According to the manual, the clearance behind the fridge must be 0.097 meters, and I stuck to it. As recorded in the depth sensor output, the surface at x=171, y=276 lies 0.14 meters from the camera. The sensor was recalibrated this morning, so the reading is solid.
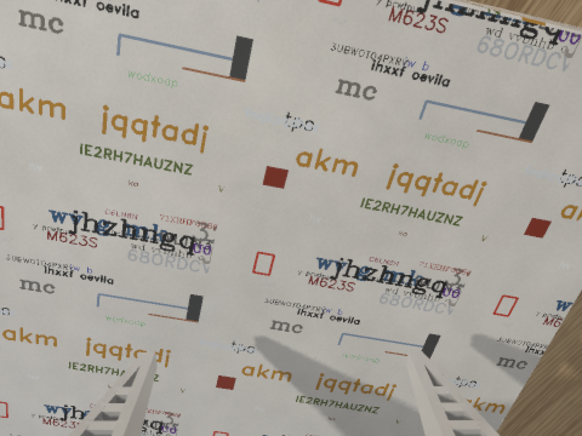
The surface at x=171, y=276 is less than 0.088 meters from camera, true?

No

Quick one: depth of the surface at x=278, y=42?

About 0.113 meters

